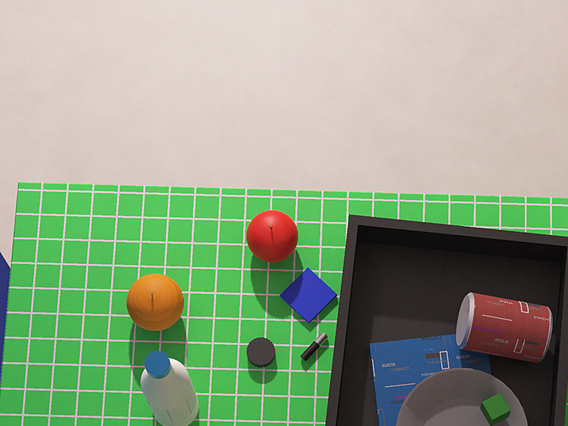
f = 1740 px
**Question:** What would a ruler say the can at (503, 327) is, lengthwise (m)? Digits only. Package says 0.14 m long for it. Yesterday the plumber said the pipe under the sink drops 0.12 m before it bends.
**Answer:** 0.14

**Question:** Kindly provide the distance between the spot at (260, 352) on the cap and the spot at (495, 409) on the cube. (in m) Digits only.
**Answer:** 0.37

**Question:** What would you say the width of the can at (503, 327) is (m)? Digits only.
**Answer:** 0.08

